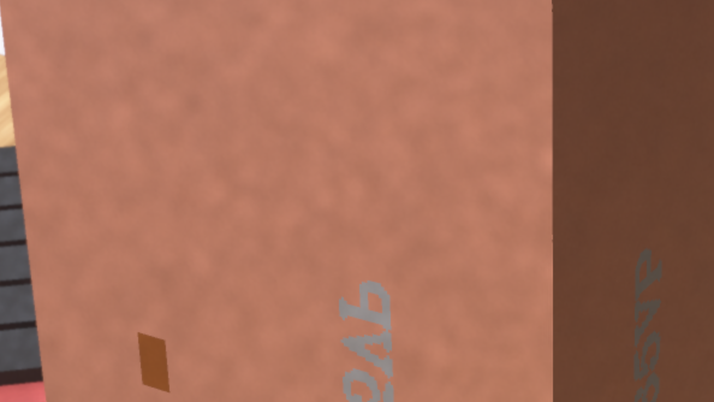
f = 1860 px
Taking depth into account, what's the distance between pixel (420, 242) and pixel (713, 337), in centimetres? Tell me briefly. approx 4.8 cm
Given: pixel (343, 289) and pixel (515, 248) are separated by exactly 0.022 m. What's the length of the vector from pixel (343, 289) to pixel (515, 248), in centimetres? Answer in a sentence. I get 2.2 cm.
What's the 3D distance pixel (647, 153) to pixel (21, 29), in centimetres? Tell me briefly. Straight line: 6.8 cm.
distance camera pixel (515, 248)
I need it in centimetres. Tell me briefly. 17.4 cm from the camera.
